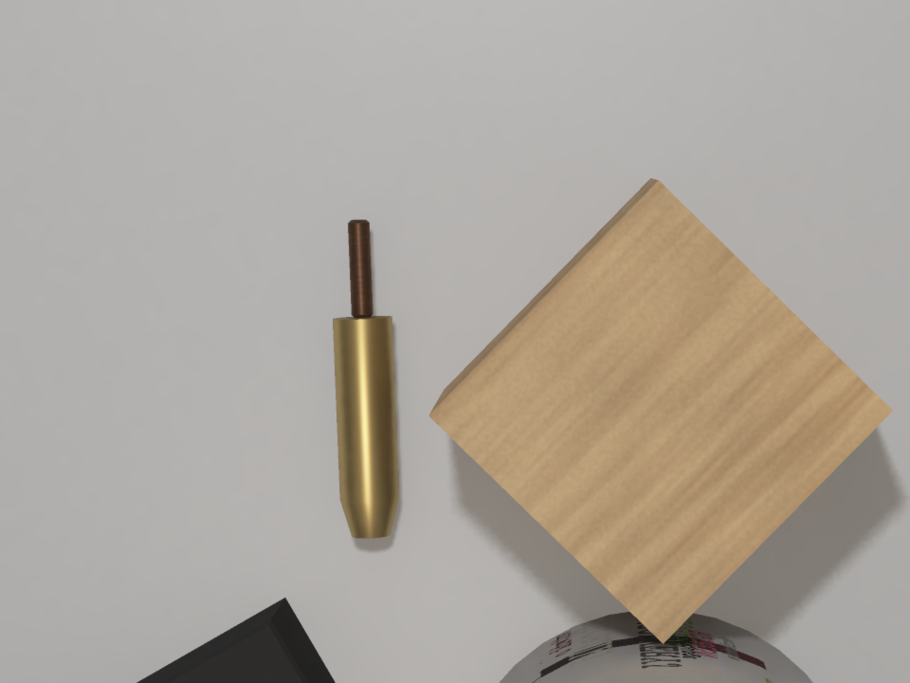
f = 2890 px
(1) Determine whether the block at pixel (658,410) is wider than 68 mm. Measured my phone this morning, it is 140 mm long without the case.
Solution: No.
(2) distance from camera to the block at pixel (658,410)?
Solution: 484 mm.
